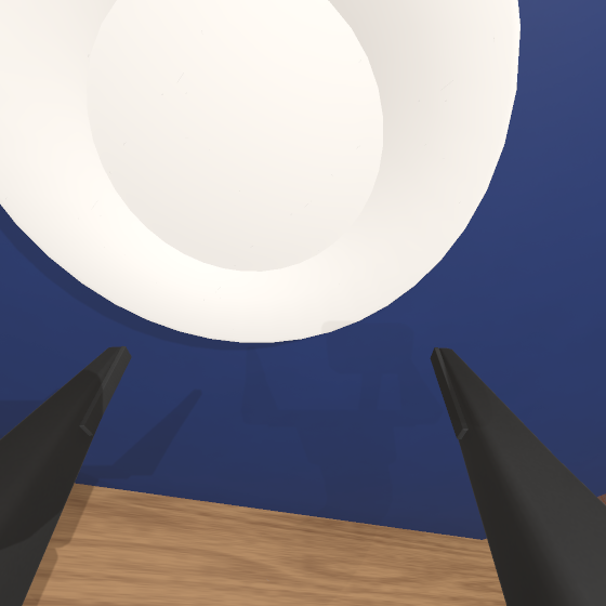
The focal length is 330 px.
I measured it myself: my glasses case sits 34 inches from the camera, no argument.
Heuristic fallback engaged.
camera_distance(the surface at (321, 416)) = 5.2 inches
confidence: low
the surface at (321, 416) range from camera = 13 inches
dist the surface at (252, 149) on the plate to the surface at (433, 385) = 9.7 inches
